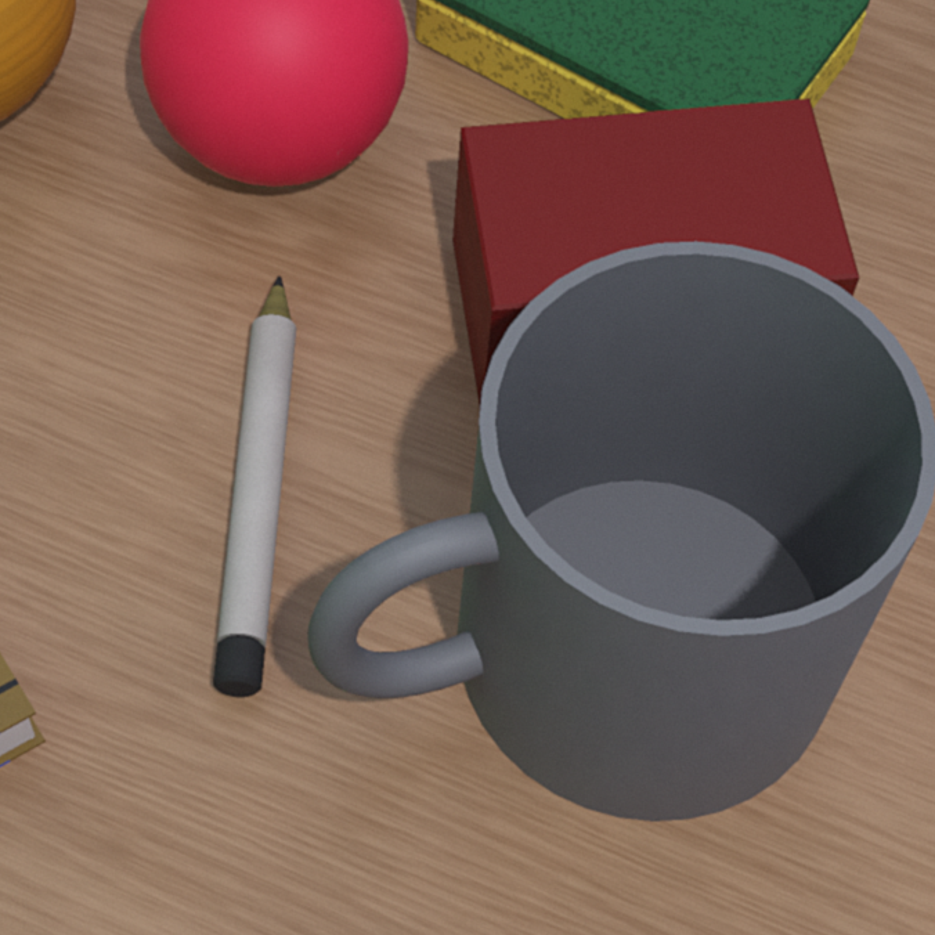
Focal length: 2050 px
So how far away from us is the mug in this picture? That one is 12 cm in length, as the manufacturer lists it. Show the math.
Actual size ~ 12.0 cm, as given
Opposite edges: (517, 765), (776, 258)
Apparent size = sqrt((776 - 517)**2 + (765 - 258)**2) = 569 px
Distance = focal length * actual size / apparent size = 2050 * 12.0 / 569 = 43.2 cm
